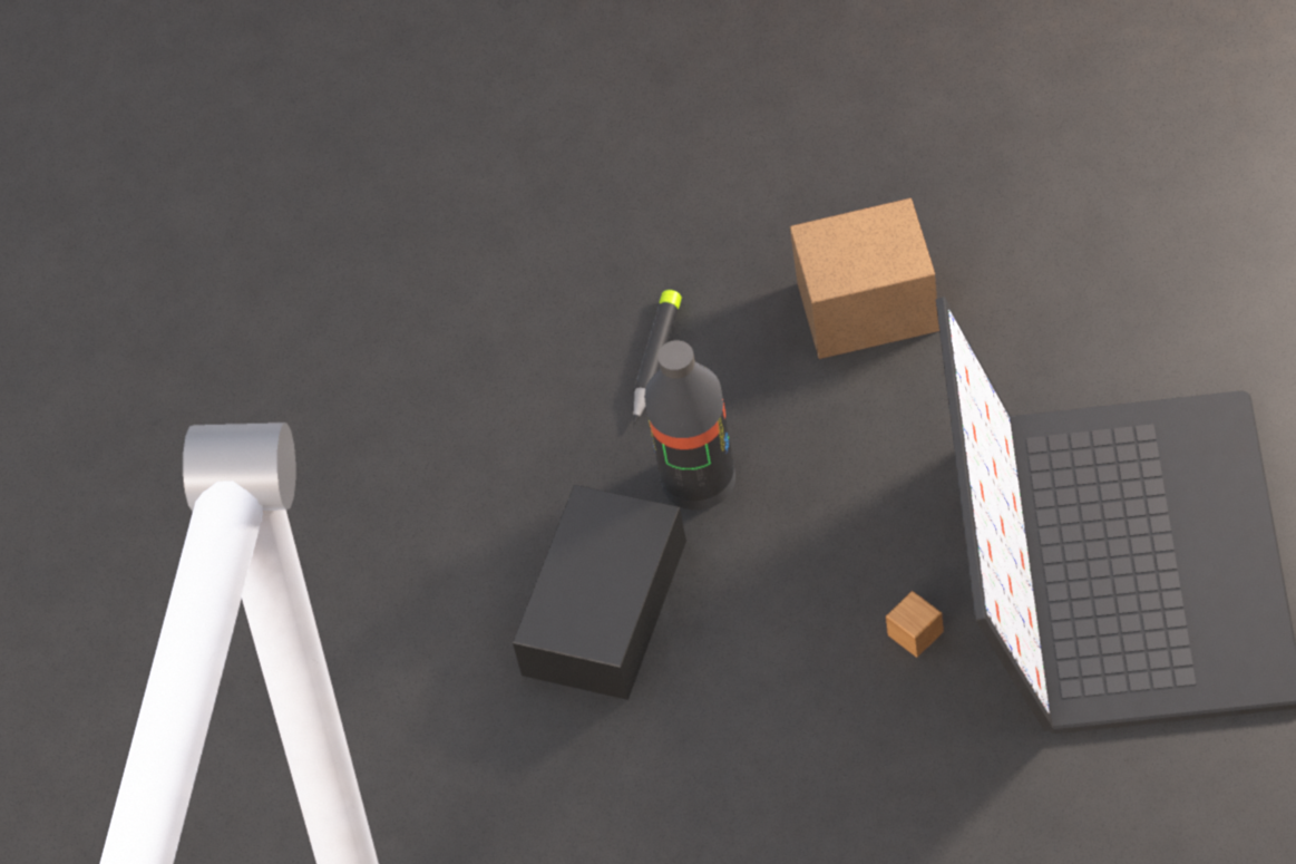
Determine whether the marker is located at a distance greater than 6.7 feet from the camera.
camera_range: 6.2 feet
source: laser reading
nope
